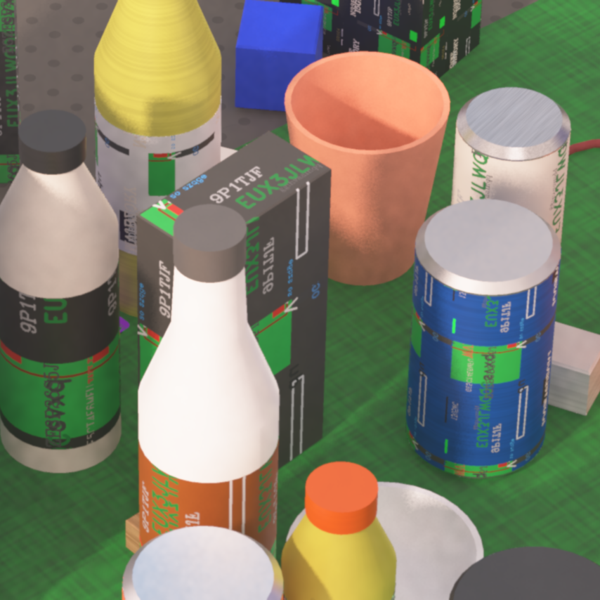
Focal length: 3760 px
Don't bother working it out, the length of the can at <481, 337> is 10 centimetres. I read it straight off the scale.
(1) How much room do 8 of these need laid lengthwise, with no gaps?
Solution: 80 centimetres
